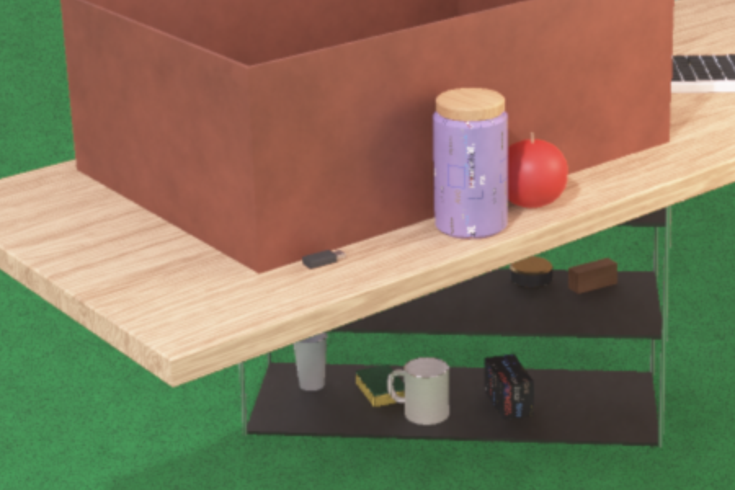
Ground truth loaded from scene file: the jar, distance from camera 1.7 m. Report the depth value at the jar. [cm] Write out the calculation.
Distance from the camera = 170.0 cm (given)
There's nothing to calculate: the depth is 170.0 cm.
